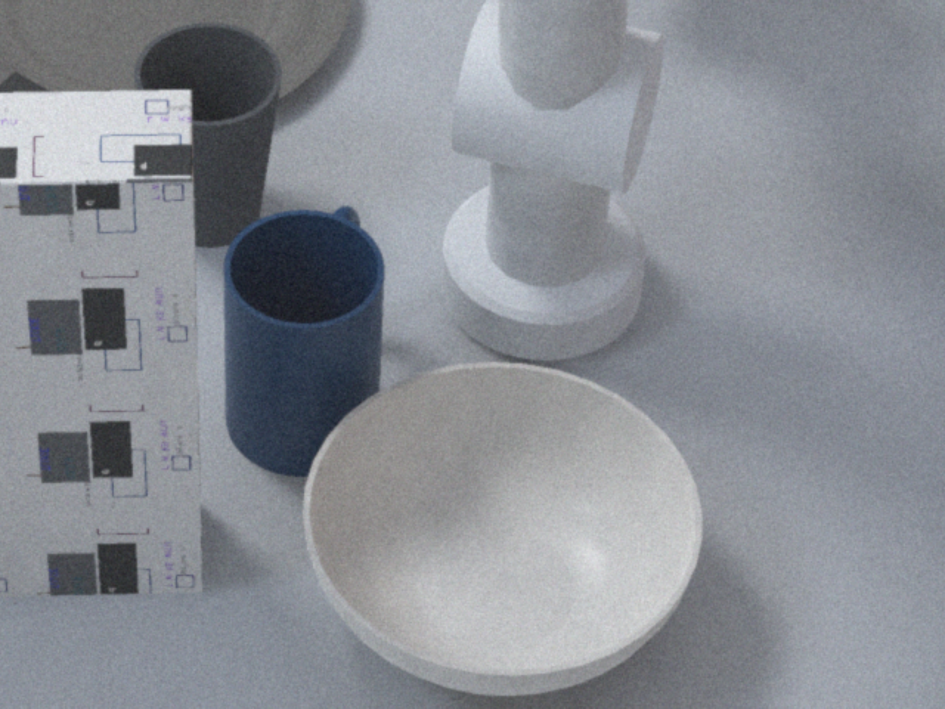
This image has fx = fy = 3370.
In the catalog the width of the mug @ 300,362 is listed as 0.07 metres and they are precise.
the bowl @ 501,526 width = 0.17 metres.
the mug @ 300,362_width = 0.07 metres.
